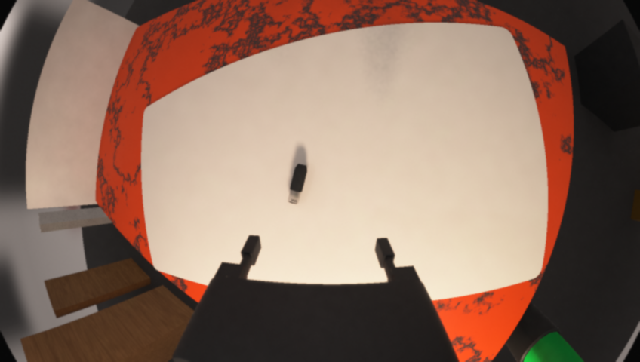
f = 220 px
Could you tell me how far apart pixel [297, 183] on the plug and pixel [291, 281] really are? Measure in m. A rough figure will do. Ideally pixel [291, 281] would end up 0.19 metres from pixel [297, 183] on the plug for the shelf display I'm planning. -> 0.13 metres
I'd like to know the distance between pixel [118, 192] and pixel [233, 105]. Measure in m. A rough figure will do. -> 0.44 metres
